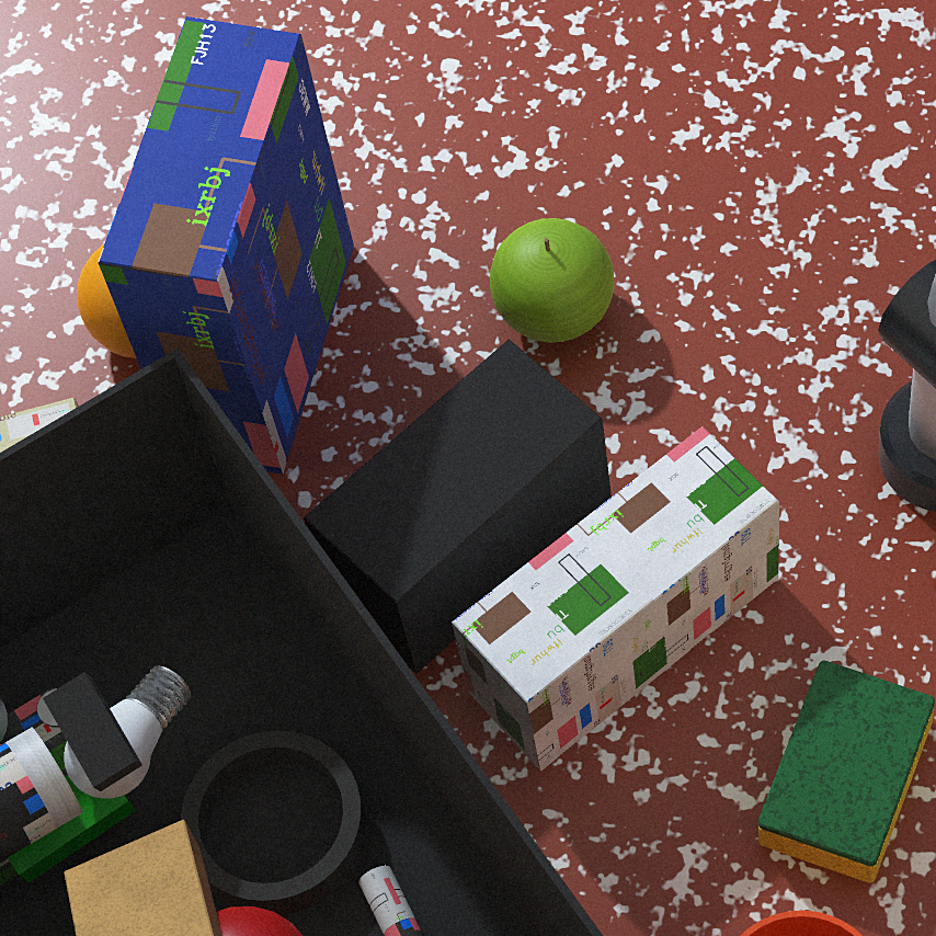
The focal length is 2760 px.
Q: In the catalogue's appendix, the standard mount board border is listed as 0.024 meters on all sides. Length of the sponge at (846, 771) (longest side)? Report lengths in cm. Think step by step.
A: Depth ~ 145.3 cm
Edges: (812, 861), (879, 678)
Span in the image = sqrt((879 - 812)**2 + (861 - 678)**2) = 195 px
True span = depth * span in the image / focal length = 145.3 * 195 / 2760 = 10.3 cm
